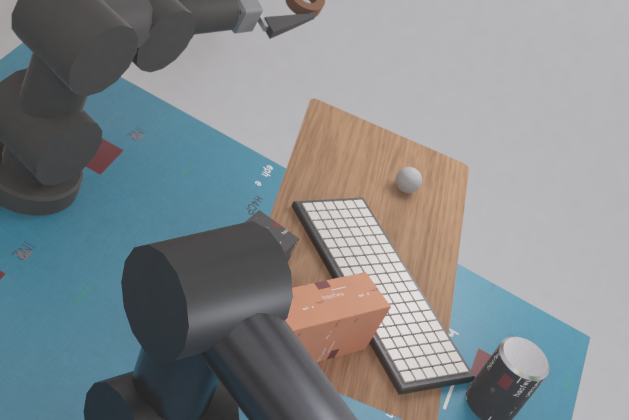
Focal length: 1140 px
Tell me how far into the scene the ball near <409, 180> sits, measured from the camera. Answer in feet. approximately 6 feet
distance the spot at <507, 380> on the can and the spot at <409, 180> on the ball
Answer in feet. approximately 1.5 feet
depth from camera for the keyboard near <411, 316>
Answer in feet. approximately 5.4 feet
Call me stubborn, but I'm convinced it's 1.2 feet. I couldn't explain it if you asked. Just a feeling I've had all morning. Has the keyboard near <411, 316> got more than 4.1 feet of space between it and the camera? yes
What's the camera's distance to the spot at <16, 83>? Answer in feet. approximately 4.8 feet
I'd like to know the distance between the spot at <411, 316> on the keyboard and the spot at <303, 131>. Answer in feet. approximately 1.4 feet
